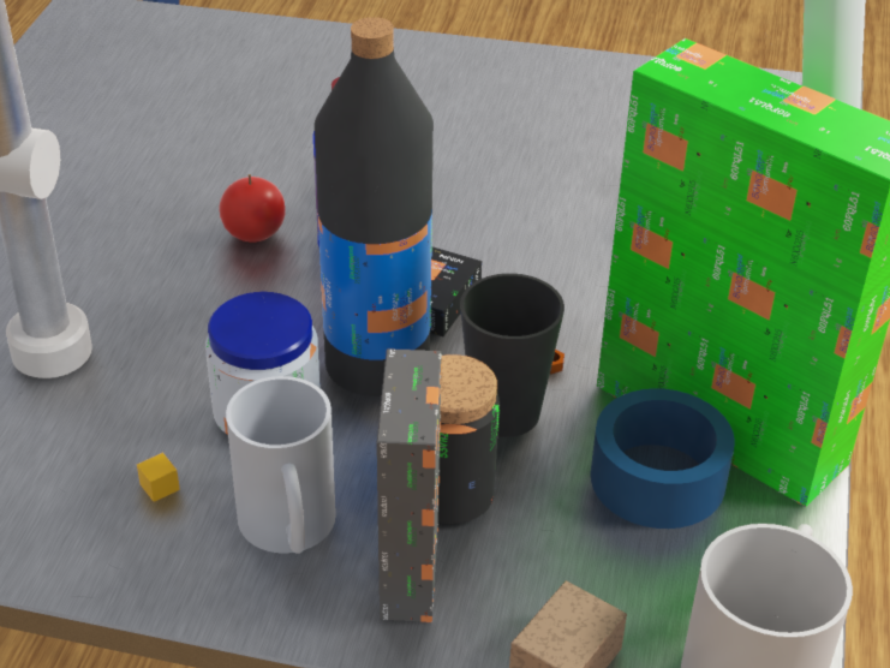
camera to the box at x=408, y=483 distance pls The box at x=408, y=483 sits about 956 millimeters away.
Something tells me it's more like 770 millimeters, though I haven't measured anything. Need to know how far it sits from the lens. 956 millimeters, roughly.
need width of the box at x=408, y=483 About 38 millimeters across.
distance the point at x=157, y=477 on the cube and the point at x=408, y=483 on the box Close to 252 millimeters.
